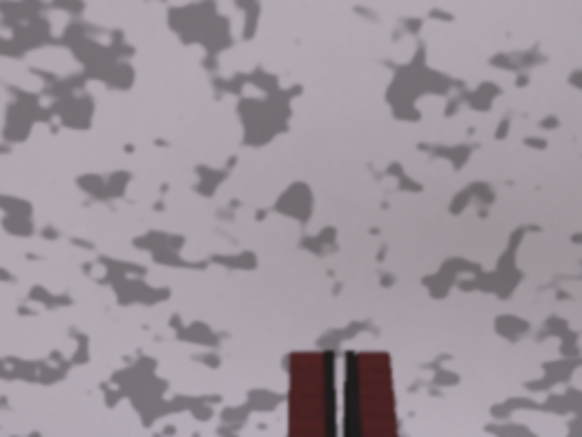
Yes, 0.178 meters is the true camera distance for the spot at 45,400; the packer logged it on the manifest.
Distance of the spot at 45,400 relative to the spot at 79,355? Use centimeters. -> 1.1 cm
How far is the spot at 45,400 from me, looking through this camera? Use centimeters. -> 17.8 cm
